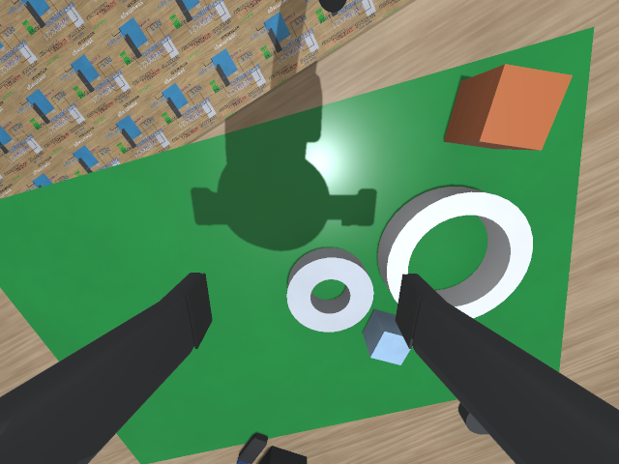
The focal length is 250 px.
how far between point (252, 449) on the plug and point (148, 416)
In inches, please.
4.6
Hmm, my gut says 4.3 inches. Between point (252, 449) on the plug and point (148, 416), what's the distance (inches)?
4.6
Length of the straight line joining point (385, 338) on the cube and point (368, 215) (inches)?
4
